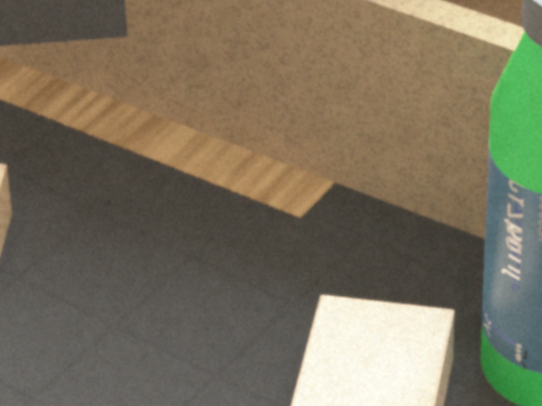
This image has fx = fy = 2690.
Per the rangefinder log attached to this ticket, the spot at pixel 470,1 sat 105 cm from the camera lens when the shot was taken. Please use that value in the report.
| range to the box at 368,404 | 85 cm |
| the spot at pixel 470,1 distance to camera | 105 cm |
